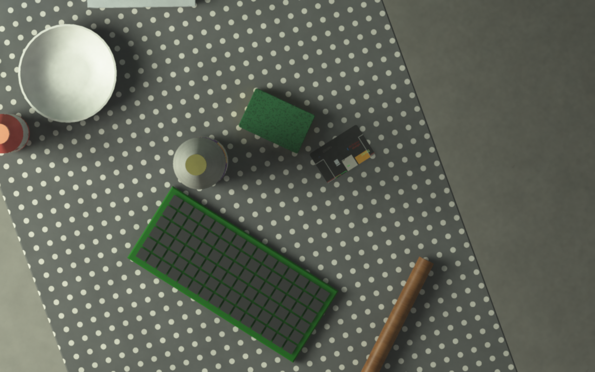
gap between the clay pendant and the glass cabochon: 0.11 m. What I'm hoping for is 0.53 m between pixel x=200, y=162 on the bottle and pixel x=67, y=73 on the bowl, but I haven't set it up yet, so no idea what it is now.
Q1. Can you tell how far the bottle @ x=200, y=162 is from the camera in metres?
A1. 3.57 m

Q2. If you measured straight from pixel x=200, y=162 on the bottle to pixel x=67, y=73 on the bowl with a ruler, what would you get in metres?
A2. 0.39 m

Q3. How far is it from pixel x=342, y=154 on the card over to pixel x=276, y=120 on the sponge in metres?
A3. 0.12 m

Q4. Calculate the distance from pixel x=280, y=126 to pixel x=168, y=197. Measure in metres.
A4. 0.2 m

